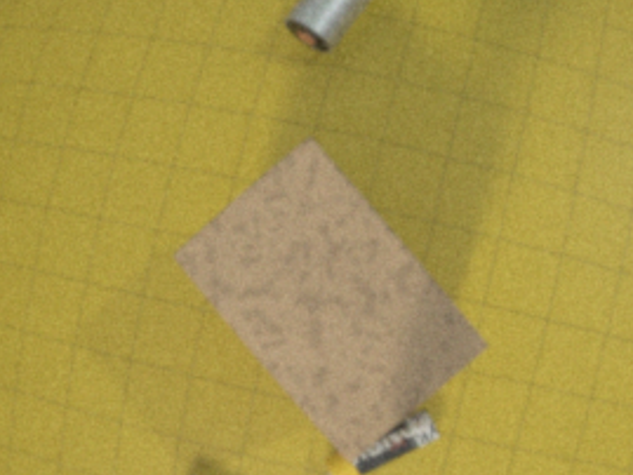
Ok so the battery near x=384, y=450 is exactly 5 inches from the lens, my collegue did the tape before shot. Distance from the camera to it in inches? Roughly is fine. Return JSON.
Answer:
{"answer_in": 5}
